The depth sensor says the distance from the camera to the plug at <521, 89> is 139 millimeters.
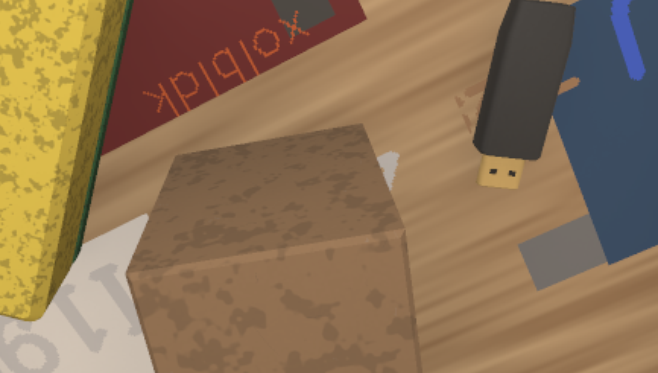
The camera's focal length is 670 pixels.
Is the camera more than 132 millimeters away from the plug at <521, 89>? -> yep
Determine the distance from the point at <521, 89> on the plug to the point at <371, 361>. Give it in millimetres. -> 66 millimeters
